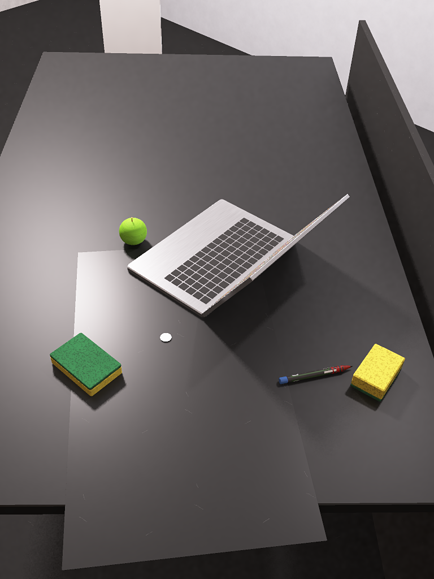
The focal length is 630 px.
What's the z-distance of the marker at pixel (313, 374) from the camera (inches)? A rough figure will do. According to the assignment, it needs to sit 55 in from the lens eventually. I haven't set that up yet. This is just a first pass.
44
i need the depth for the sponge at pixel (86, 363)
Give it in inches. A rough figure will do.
43
